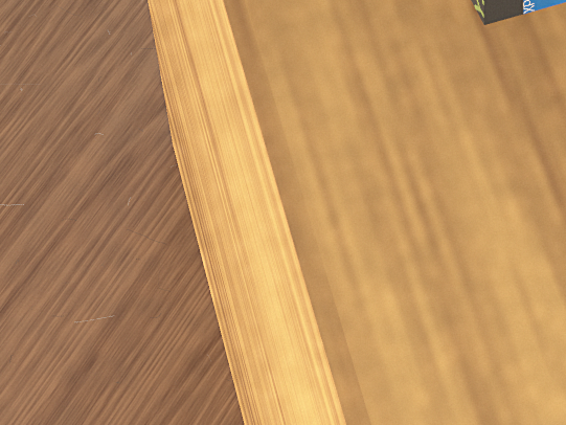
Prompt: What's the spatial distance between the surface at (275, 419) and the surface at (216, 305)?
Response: Around 19.9 centimeters

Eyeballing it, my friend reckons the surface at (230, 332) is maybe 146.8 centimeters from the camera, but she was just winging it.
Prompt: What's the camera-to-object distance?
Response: Around 72.3 centimeters

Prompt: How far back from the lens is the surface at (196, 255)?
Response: Around 81.4 centimeters

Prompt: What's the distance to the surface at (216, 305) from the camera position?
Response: Around 78.3 centimeters

